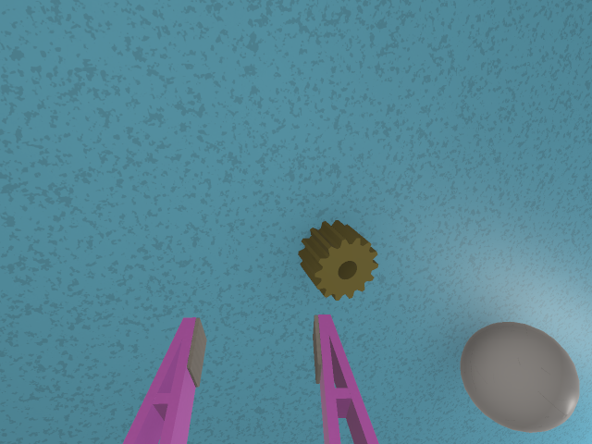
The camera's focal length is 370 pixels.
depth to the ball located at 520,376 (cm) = 21
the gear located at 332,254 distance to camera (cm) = 16
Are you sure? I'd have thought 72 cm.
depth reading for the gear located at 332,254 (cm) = 16
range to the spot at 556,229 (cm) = 24
